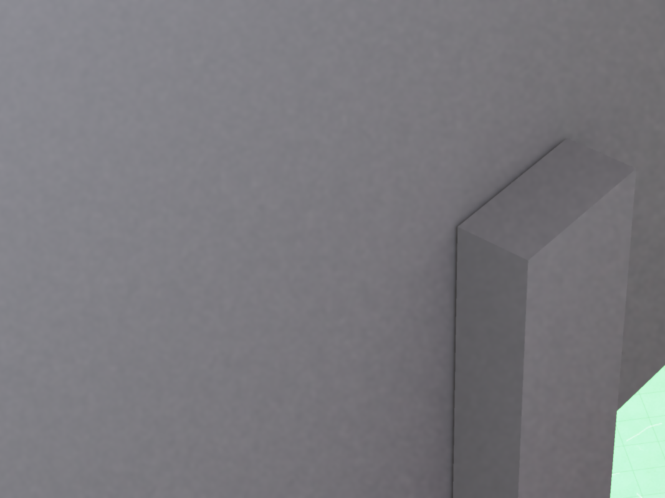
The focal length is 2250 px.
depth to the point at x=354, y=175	0.595 meters
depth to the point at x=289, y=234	0.581 meters
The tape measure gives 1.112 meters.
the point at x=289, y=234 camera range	1.112 meters
